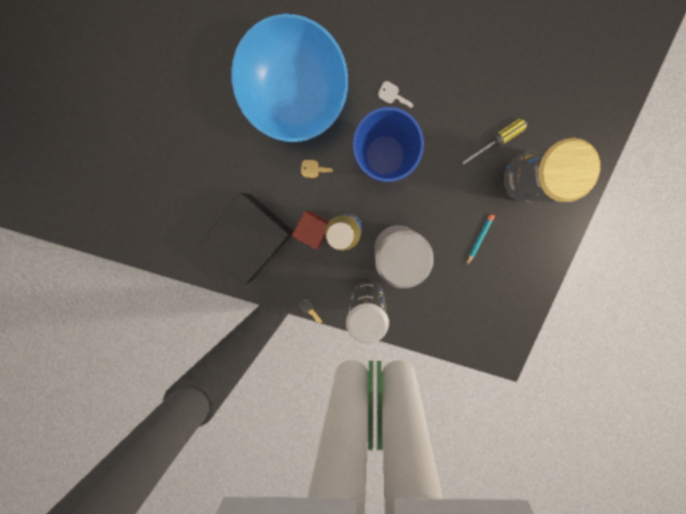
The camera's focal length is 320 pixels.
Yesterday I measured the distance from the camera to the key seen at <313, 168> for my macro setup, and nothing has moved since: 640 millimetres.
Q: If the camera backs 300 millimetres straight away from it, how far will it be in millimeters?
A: 940 millimetres
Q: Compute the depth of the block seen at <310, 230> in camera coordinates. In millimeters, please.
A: about 611 millimetres
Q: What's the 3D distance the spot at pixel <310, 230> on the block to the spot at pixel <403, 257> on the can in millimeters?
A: about 192 millimetres
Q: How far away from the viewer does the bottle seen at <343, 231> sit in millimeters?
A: about 477 millimetres
